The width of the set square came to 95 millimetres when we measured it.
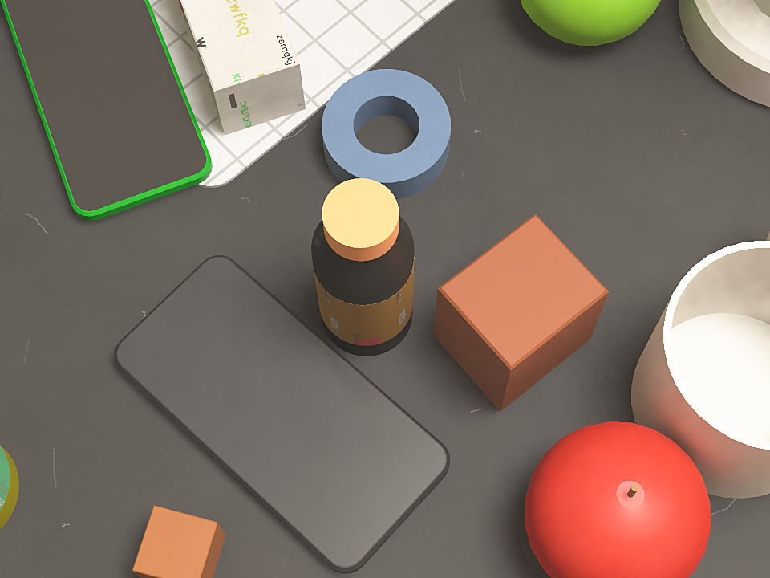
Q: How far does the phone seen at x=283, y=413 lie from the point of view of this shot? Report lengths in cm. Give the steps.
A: Actual size ≈ 7.3 cm
Edge pixels: (226, 470), (337, 350)
Apparent size = sqrt((337 - 226)^2 + (470 - 350)^2) = 163 px
Focal length ≈ 1320 px
Depth = focal length * actual size / apparent size = 1320 * 7.3 / 163 = 59.1 cm
